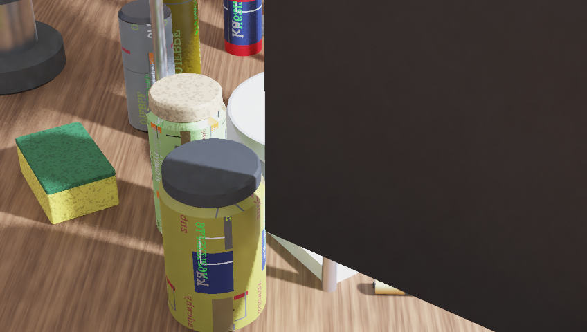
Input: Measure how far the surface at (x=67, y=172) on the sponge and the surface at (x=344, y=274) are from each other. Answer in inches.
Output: The Euclidean distance from the surface at (x=67, y=172) on the sponge to the surface at (x=344, y=274) measures 10.7 in.
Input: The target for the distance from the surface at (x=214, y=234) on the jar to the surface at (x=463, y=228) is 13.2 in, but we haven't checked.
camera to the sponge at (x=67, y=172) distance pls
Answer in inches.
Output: The sponge at (x=67, y=172) sits 32.8 in from the camera.
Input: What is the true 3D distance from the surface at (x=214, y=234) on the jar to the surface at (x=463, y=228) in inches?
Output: The distance from the surface at (x=214, y=234) on the jar to the surface at (x=463, y=228) is 7.4 in.
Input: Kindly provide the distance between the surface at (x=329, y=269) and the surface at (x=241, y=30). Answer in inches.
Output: The segment joining the surface at (x=329, y=269) and the surface at (x=241, y=30) has a length of 17.2 in.
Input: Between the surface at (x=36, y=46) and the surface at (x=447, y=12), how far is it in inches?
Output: The segment joining the surface at (x=447, y=12) and the surface at (x=36, y=46) has a length of 26.7 in.
